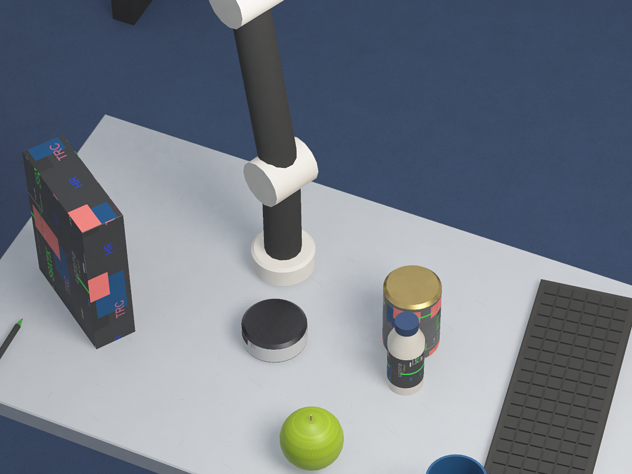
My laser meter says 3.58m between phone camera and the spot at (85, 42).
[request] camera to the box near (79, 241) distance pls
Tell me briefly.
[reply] It's 2.39m away.
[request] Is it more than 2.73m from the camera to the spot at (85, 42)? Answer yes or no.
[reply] yes
